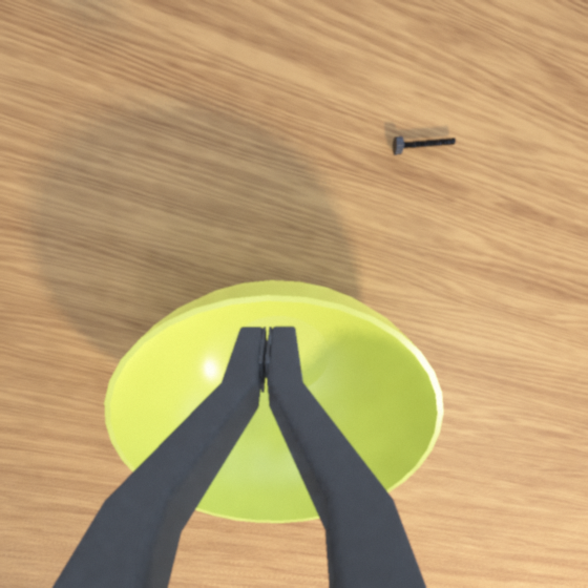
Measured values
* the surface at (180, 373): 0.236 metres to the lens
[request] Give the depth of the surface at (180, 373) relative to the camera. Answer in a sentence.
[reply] The surface at (180, 373) is at a depth of 0.236 metres.
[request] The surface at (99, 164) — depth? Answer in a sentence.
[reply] The surface at (99, 164) is at a depth of 0.187 metres.
